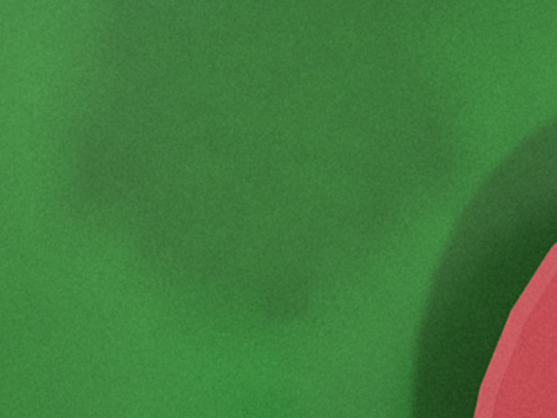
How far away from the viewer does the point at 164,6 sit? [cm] roughly 13.4 centimetres
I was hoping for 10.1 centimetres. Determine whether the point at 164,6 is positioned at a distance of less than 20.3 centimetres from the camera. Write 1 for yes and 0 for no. 1
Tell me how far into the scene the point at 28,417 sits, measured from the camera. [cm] roughly 11.1 centimetres
